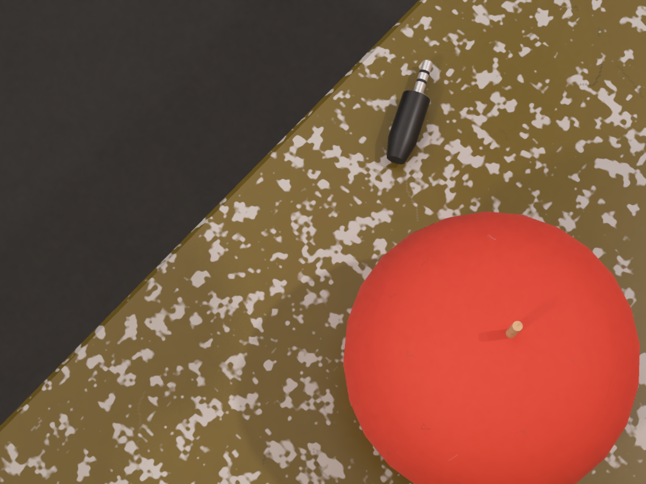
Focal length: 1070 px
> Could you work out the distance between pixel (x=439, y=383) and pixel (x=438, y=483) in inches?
The Euclidean distance from pixel (x=439, y=383) to pixel (x=438, y=483) measures 1.2 in.
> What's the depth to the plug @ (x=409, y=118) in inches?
In camera coordinates, the plug @ (x=409, y=118) has a depth of 14 in.
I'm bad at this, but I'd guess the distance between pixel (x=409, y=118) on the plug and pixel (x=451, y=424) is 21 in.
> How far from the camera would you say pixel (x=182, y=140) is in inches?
The camera is separated from pixel (x=182, y=140) by 52.4 in.
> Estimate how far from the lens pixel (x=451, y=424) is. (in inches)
Pixel (x=451, y=424) has a depth from the camera of 10.6 in.
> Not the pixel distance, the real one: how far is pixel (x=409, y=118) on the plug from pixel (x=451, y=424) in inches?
A straight line from pixel (x=409, y=118) on the plug to pixel (x=451, y=424) would be 4.8 in long.
